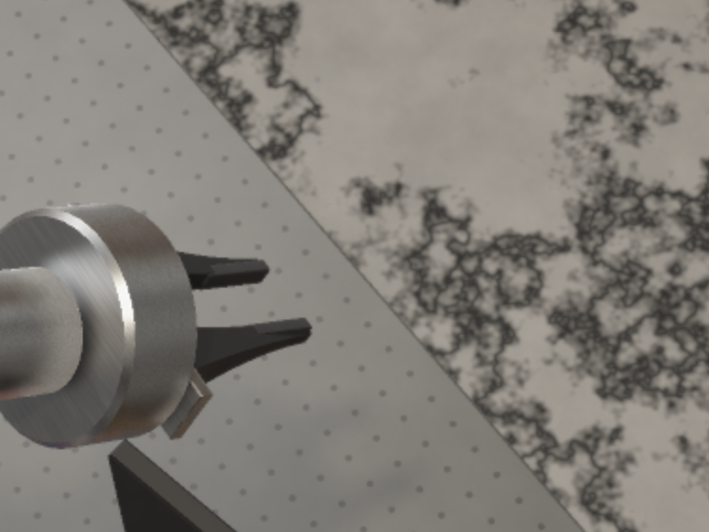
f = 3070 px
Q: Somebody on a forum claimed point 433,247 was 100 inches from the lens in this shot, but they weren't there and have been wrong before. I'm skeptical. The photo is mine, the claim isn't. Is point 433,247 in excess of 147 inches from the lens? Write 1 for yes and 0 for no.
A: 0
